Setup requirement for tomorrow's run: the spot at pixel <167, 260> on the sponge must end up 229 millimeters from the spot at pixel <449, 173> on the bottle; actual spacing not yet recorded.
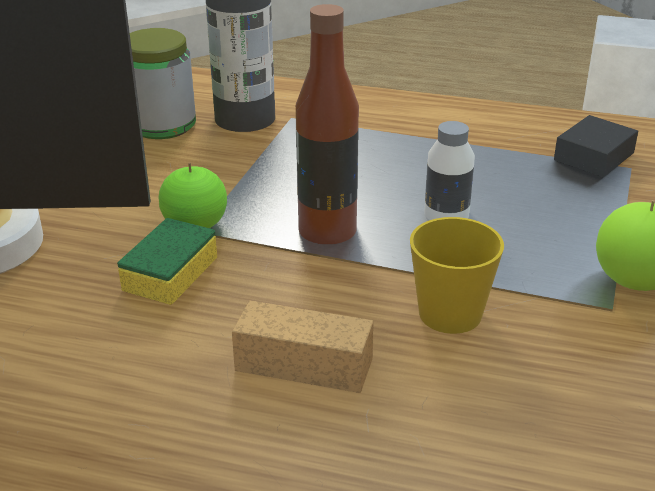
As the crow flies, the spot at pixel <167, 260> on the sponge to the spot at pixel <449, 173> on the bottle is 291 millimeters.
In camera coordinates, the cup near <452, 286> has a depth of 792 millimeters.
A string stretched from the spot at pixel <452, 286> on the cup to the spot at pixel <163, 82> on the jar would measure 477 millimeters.
